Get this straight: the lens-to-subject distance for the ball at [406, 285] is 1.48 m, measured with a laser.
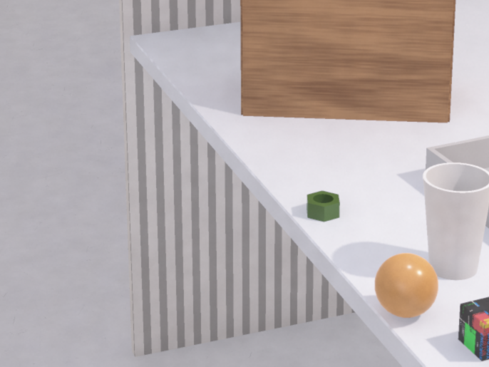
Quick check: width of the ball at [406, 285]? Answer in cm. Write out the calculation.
Depth ≈ 148.0 cm (given)
Endpoints: (383, 262), (429, 308)
Span in pixels = √((429 − 383)² + (308 − 262)²) = 65 px
Focal length ≈ 1430 px
Real span = depth × span in pixels / focal length = 148.0 × 65 / 1430 = 6.7 cm
